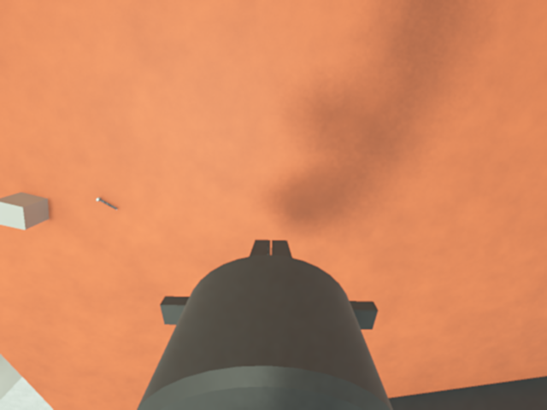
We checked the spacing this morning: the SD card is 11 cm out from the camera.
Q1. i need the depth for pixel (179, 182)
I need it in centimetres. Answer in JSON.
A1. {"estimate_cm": 25.1}

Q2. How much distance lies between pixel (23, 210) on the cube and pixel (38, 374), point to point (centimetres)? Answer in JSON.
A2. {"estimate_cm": 33.8}

